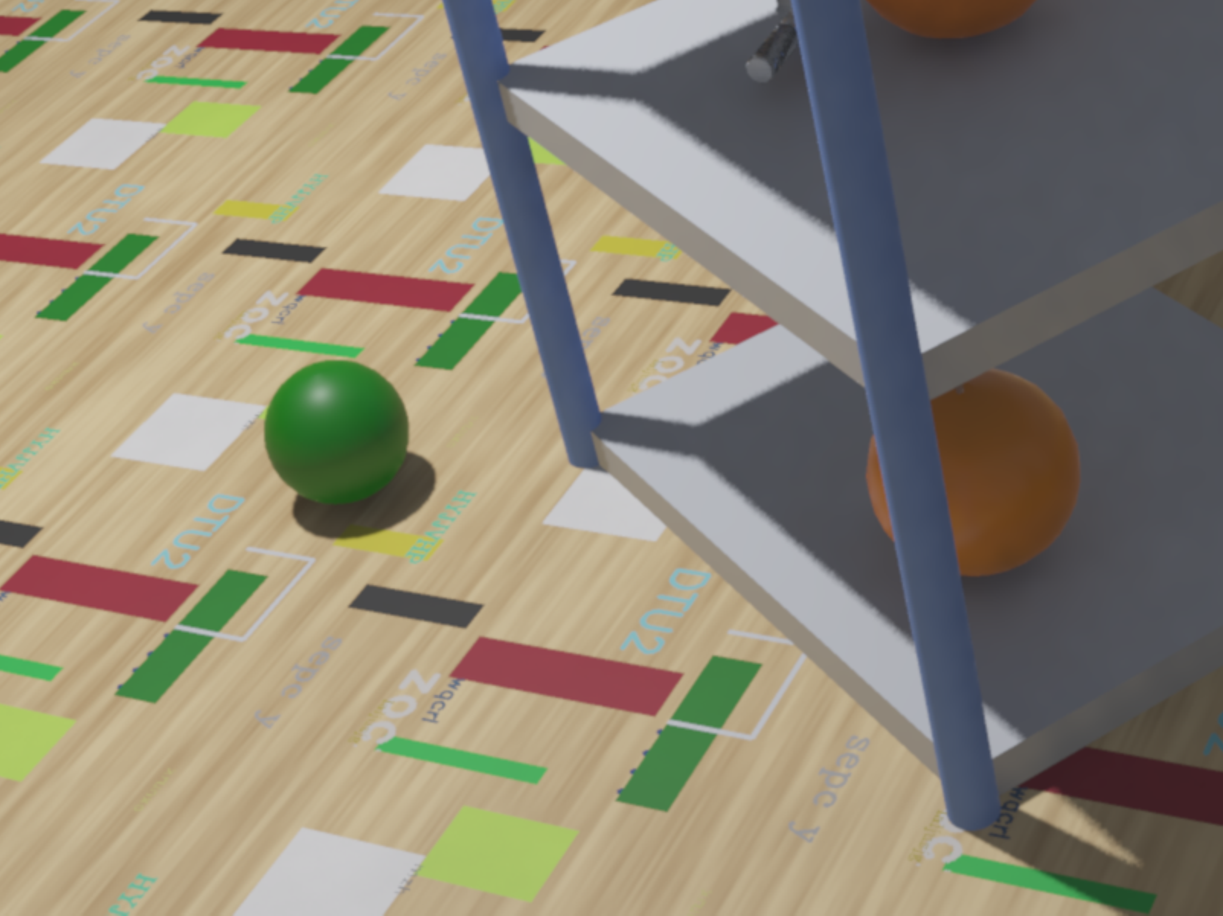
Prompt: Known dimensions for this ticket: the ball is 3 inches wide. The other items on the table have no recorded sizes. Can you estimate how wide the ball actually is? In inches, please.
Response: 3 inches

